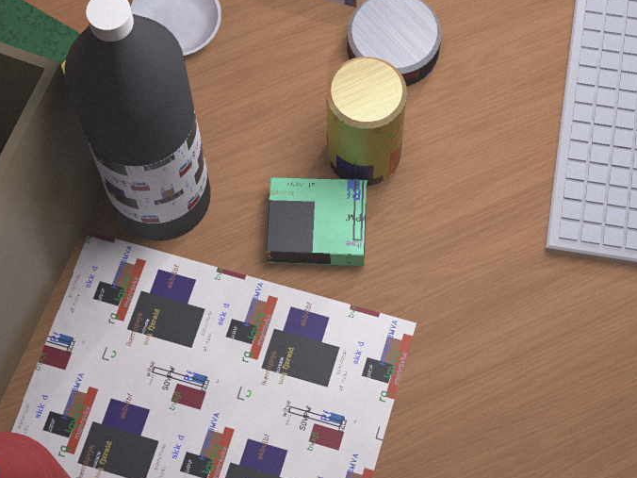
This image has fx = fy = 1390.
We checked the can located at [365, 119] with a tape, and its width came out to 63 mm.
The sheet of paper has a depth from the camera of 1160 mm.
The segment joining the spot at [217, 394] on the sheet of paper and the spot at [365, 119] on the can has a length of 260 mm.
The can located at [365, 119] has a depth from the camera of 1120 mm.
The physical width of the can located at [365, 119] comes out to 63 mm.
